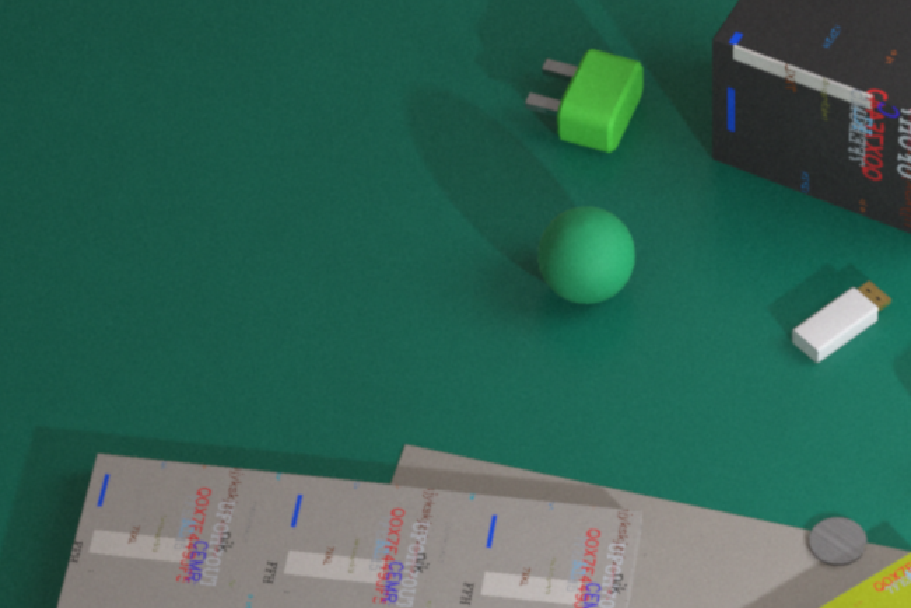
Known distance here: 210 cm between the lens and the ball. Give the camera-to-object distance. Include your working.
Distance ≈ 210.0 cm (your figure)
So the depth is 210.0 cm.
